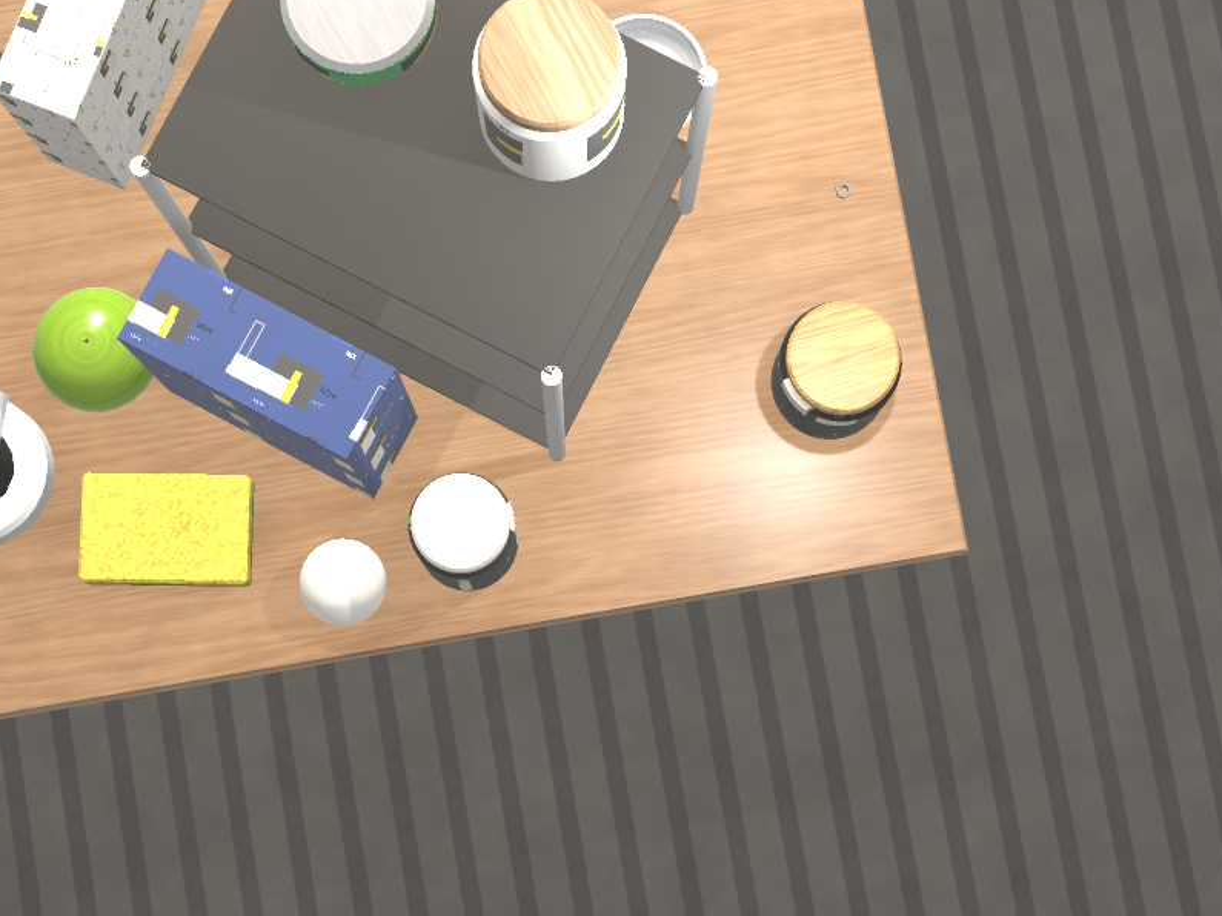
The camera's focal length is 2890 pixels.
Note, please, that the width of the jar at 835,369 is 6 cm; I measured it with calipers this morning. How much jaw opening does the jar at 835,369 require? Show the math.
Physical span = 6.0 cm (from the question)
So the width is 6.0 cm.
